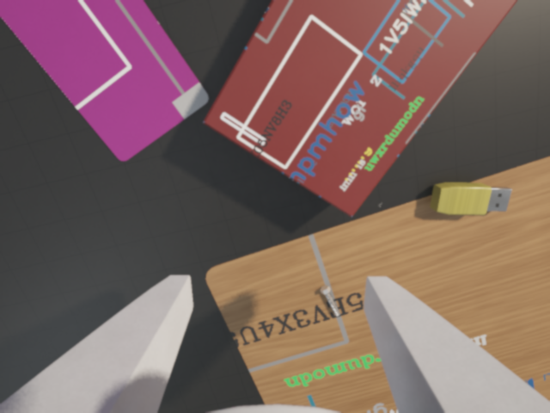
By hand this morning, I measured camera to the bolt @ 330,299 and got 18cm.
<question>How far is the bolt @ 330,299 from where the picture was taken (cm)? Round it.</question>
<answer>The camera sees the bolt @ 330,299 at a depth of 18cm.</answer>
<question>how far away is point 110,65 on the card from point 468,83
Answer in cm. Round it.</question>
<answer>Straight-line distance, point 110,65 on the card to point 468,83: 16cm.</answer>
